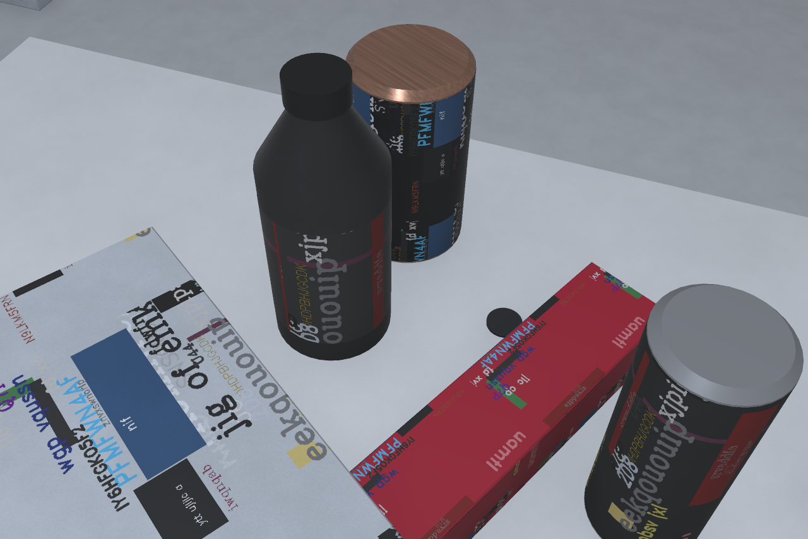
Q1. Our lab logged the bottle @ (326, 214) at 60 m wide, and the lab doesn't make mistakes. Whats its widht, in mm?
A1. About 60 millimetres, going by the photo. Is 60 m a typo?

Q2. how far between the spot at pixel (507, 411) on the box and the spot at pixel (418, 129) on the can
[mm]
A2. 143 millimetres.

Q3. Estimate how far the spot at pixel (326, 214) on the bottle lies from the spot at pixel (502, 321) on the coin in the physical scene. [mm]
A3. 141 millimetres.

